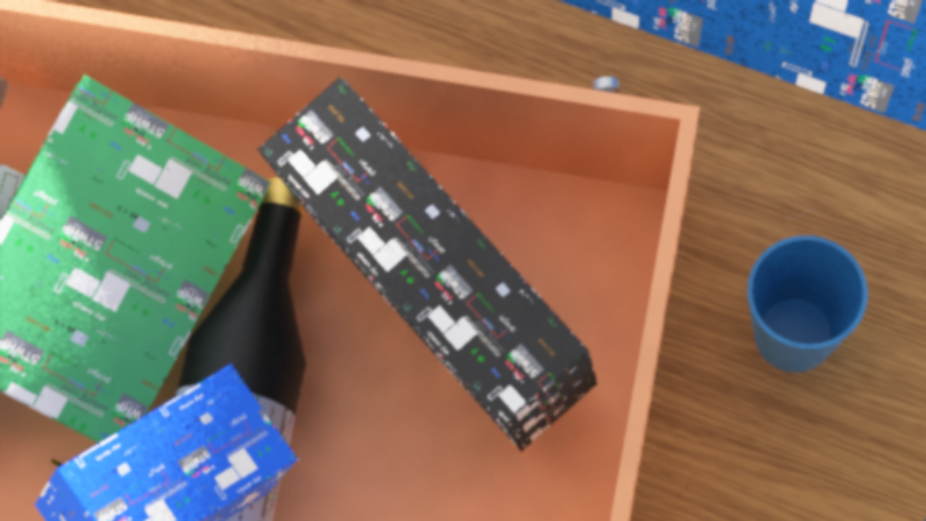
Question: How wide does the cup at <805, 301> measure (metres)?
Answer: About 0.08 m.

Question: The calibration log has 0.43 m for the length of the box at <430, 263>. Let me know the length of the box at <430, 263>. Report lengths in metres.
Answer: 0.43 m.

